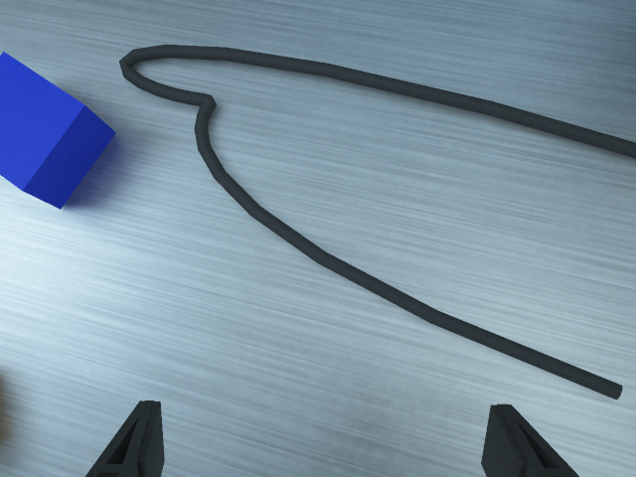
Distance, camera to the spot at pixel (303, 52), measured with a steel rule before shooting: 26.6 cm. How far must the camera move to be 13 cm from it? Going by the figure you gave, it's 13.6 cm.
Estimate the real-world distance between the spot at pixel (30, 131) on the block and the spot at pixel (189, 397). Straight line: 11.9 cm.
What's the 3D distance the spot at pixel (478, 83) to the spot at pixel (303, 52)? It comes to 7.2 cm.
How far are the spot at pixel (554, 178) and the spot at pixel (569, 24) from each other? 6.3 cm
